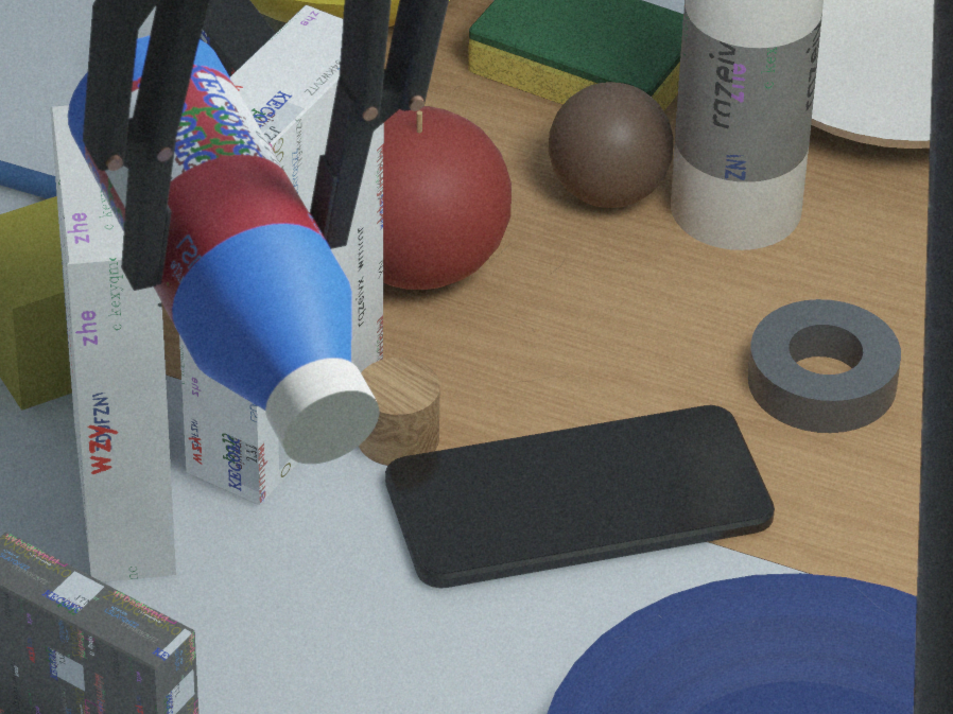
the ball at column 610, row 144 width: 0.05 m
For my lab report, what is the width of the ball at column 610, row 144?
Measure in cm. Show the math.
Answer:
Actual span ≈ 5.0 cm (your figure)
Answer: 5.0 cm
